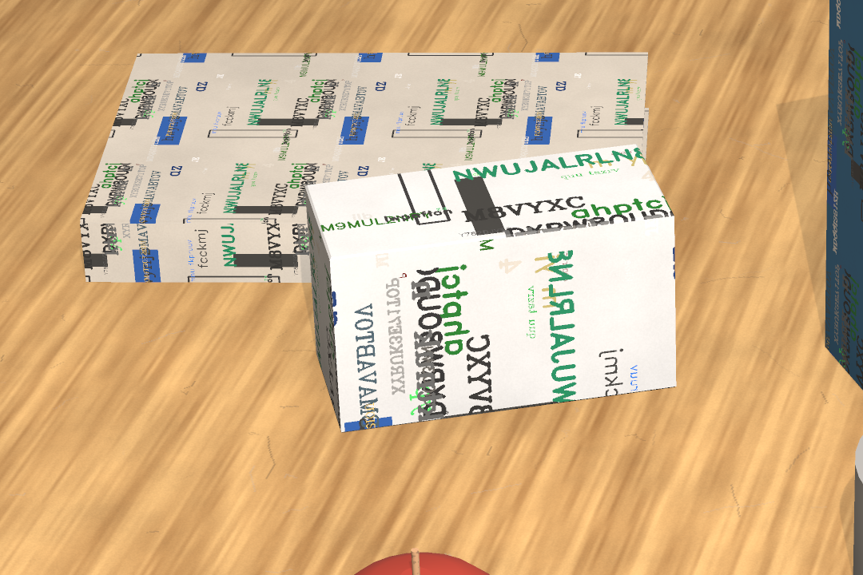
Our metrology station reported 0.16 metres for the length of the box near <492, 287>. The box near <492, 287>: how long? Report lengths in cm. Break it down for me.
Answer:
Real span = 16.0 cm (as stated)
So the length is 16.0 cm.
